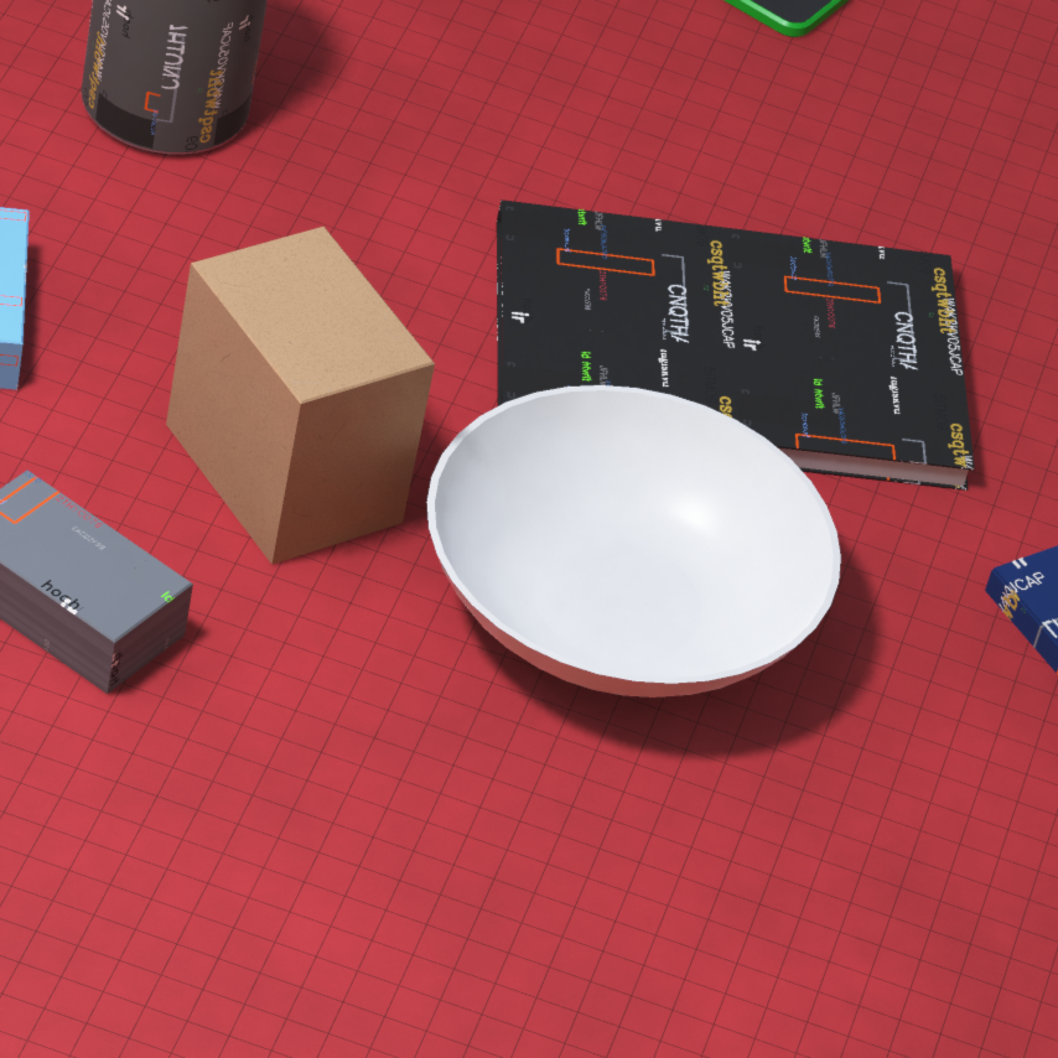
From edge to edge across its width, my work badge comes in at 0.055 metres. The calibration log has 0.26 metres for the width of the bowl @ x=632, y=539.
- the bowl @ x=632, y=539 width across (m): 0.26
